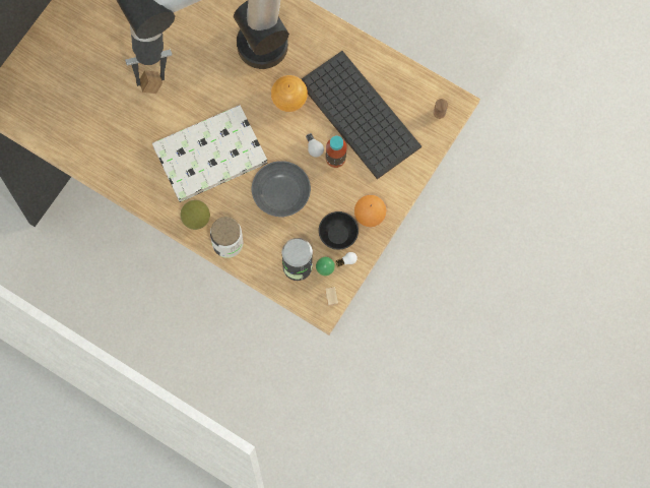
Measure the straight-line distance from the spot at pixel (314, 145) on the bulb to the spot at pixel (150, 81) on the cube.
40 centimetres
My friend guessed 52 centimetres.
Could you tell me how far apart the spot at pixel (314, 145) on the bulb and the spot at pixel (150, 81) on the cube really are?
40 centimetres
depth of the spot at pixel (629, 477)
390 centimetres
